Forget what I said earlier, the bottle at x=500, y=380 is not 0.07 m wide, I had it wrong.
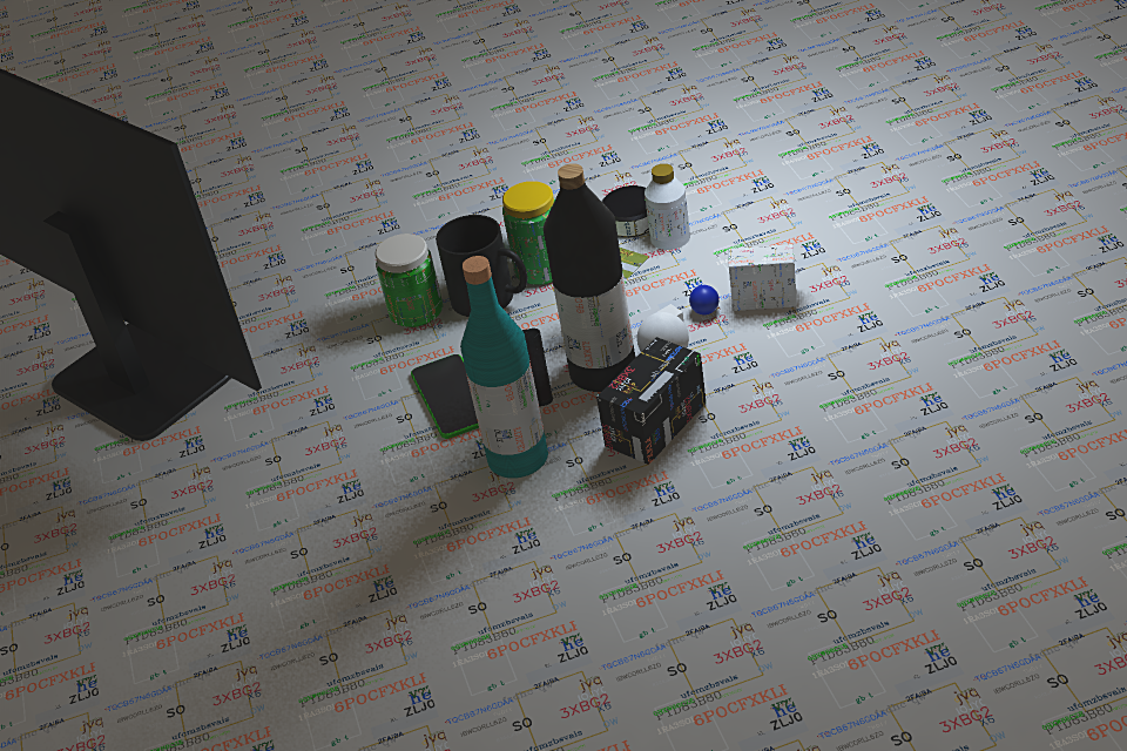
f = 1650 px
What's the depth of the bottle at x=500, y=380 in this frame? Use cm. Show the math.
Physical size: about 7.5 cm
Endpoints: (466, 373), (529, 359)
Size in pixels = sqrt((529 - 466)^2 + (373 - 359)^2) = 65 px
Distance = focal length * physical size / size in pixels = 1650 * 7.5 / 65 = 190.4 cm
